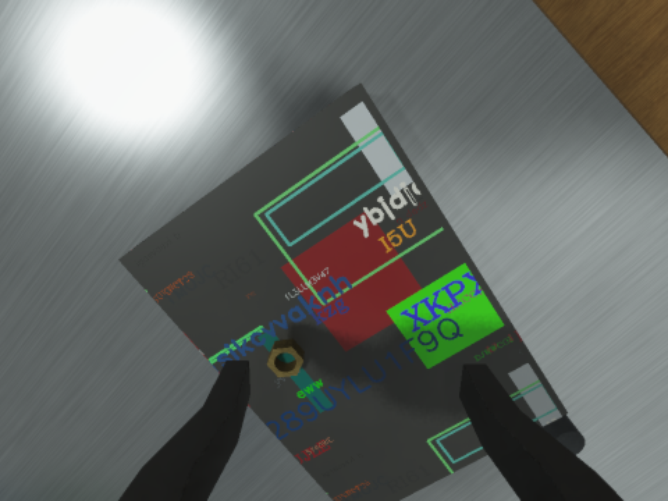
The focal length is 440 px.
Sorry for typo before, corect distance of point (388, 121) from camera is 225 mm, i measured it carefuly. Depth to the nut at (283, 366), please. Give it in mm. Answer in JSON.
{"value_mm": 223}
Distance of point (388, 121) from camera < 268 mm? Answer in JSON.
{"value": true}
